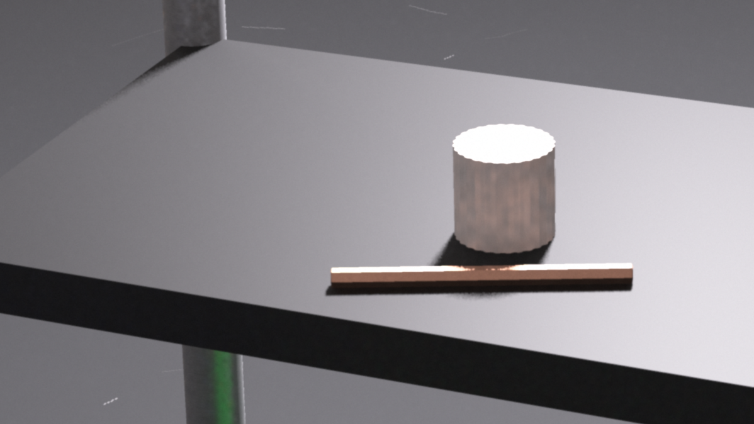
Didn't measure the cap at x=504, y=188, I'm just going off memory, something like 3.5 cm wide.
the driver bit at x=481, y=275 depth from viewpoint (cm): 81.7
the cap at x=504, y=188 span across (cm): 2.6
